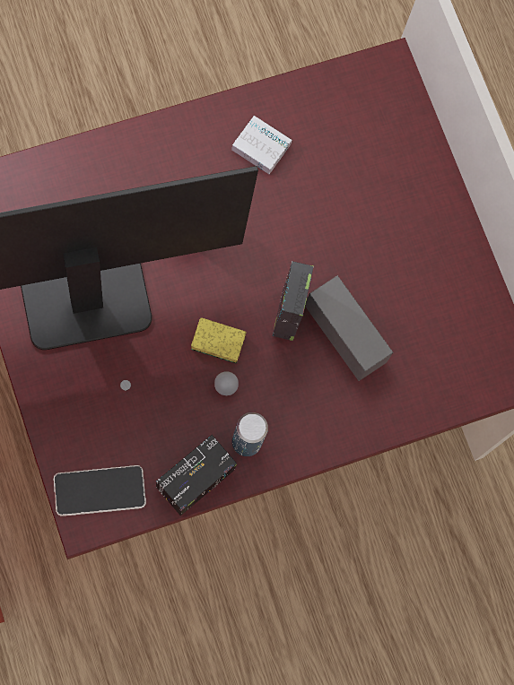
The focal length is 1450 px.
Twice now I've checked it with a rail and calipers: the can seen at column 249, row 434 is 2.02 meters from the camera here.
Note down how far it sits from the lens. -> 2.02 meters
